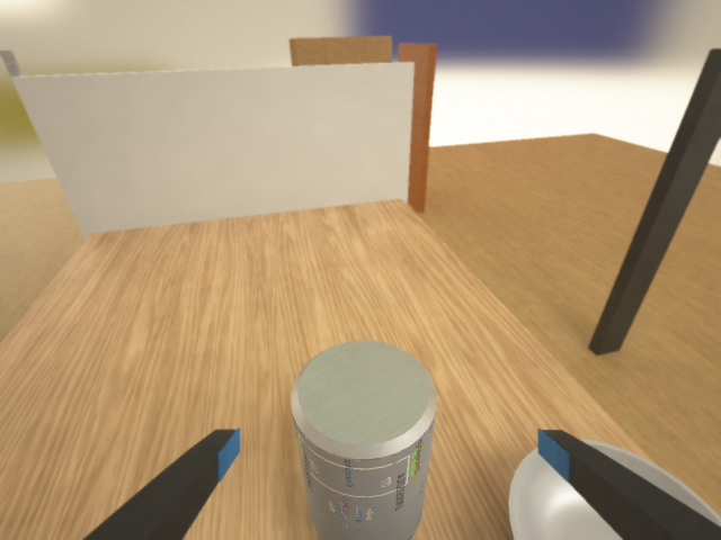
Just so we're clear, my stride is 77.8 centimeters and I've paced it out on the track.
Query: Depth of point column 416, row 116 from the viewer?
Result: 272.9 centimeters or so.
